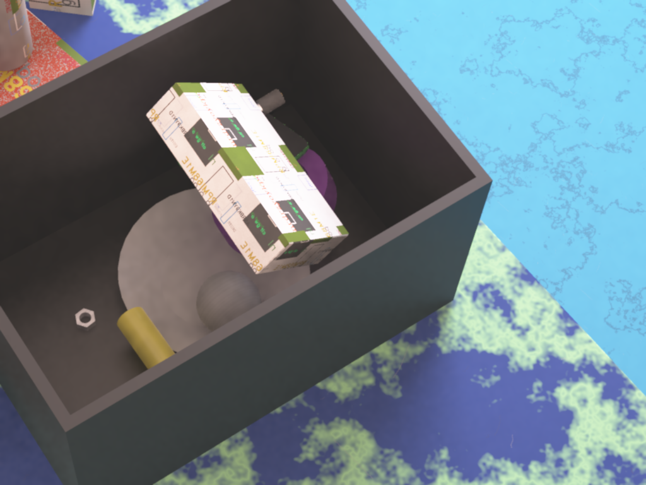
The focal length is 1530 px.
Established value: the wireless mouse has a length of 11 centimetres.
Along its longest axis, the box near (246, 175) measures 17.8 centimetres.
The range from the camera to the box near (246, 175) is 118.3 centimetres.
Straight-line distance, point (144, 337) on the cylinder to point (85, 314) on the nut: 8.3 centimetres.
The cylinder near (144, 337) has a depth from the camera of 129 centimetres.
